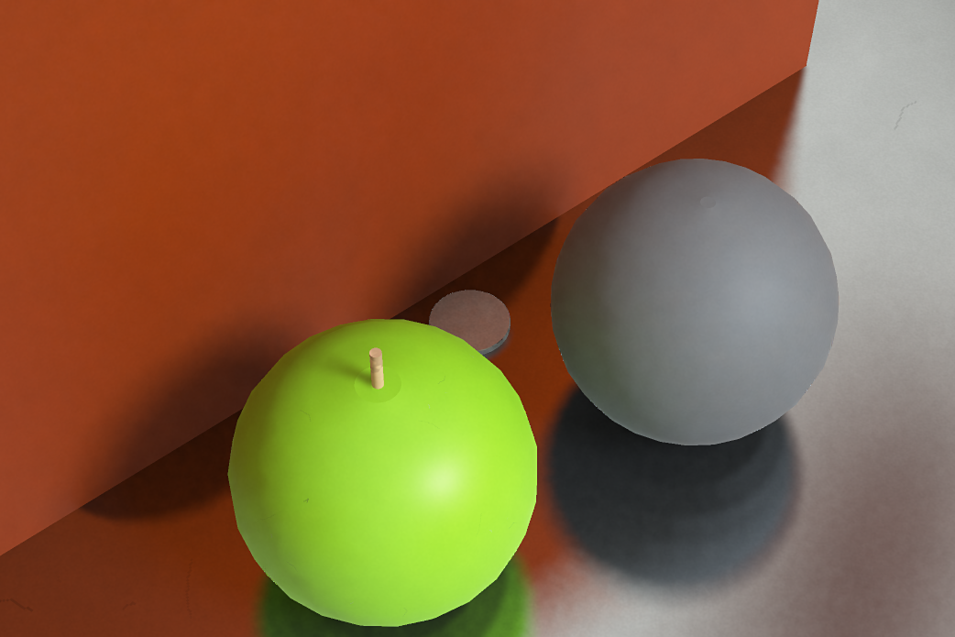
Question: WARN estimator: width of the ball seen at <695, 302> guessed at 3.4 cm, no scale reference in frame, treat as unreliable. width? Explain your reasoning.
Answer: Depth ≈ 38.5 cm
Opposite edges: (562, 355), (827, 249)
Apparent size = √((827 - 562)² + (355 - 249)²) = 285 px
Focal length ≈ 1710 px
Actual size = depth · apparent size / focal length = 38.5 · 285 / 1710 = 6.4 cm
